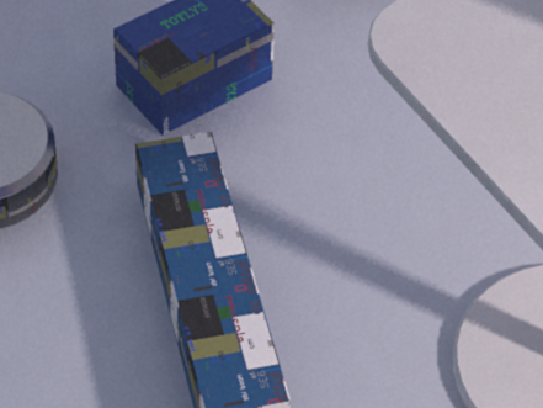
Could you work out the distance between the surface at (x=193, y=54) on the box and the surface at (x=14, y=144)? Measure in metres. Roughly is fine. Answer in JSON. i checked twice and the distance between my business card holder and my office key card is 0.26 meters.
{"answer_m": 0.12}
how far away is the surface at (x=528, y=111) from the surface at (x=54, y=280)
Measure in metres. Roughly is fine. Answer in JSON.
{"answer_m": 0.33}
